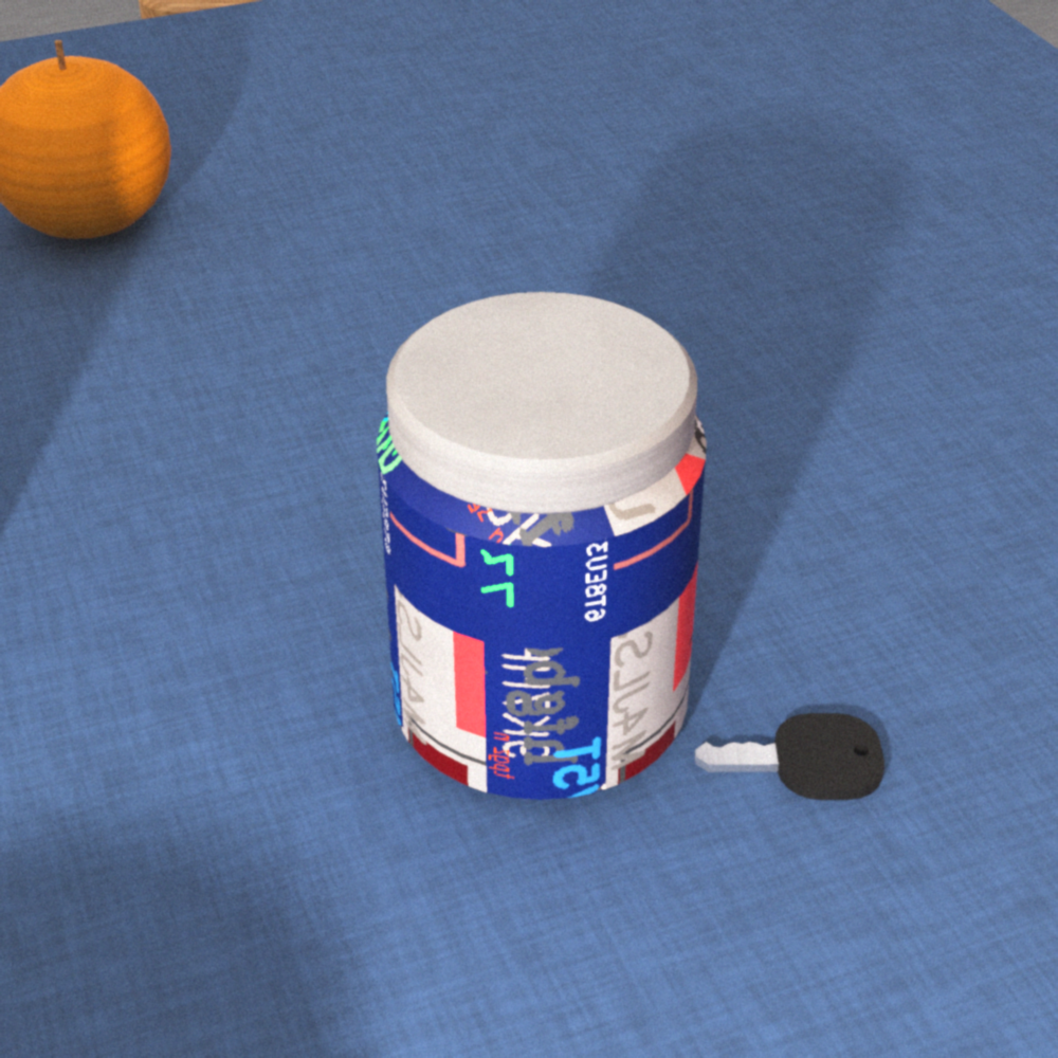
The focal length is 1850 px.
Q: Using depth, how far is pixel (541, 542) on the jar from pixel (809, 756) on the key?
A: 4.4 inches
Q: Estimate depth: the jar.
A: 16.1 inches
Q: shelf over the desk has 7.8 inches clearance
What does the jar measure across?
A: 2.9 inches
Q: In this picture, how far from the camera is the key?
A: 18.7 inches
